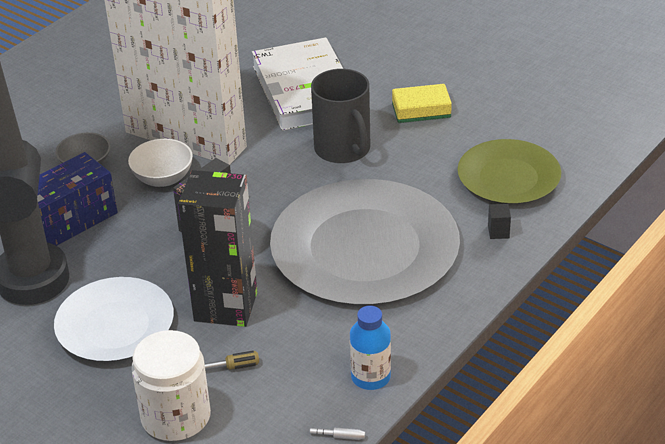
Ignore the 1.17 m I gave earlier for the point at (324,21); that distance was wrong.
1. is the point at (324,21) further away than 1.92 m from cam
yes
